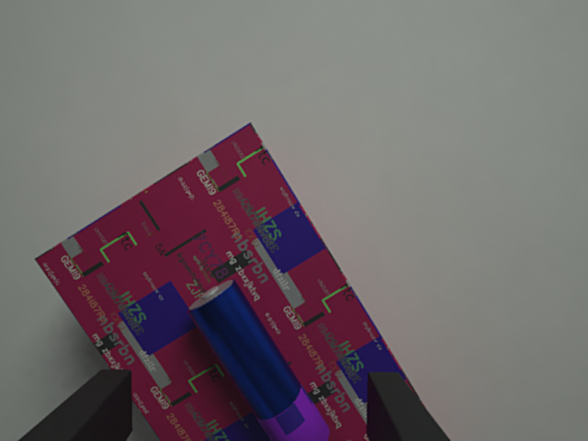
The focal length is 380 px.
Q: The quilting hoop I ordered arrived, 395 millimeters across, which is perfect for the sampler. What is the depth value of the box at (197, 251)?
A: 150 millimeters.
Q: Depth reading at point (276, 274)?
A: 152 millimeters.
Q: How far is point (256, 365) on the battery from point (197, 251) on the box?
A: 49 millimeters.
